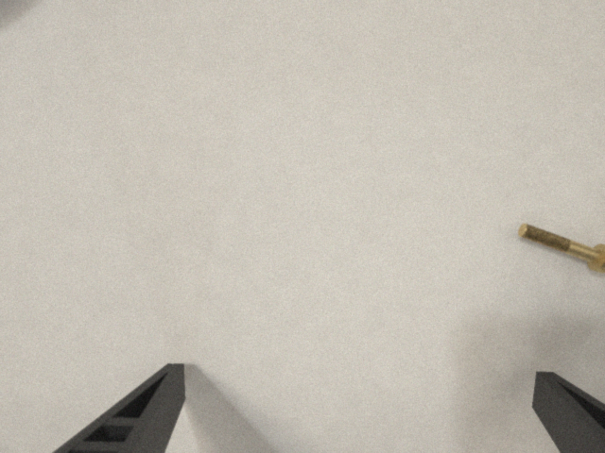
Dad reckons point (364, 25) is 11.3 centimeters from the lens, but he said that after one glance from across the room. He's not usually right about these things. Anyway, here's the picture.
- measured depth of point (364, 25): 9.9 centimeters
